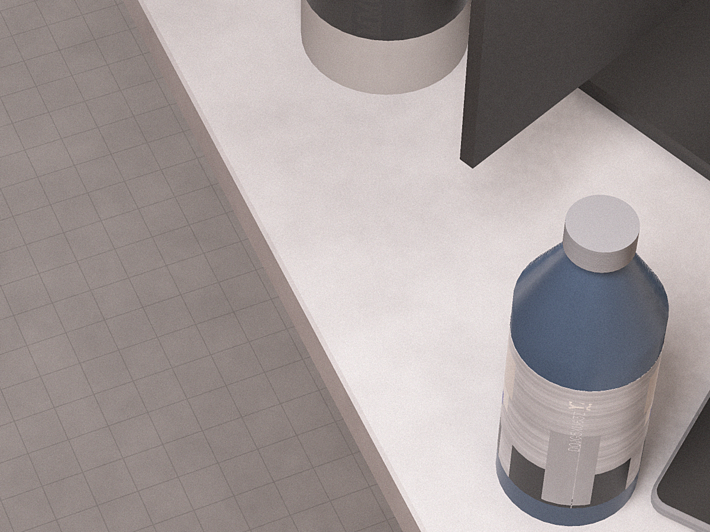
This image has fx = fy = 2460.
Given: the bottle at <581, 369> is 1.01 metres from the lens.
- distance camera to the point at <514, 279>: 1.19 metres
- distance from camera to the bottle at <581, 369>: 1.01 metres
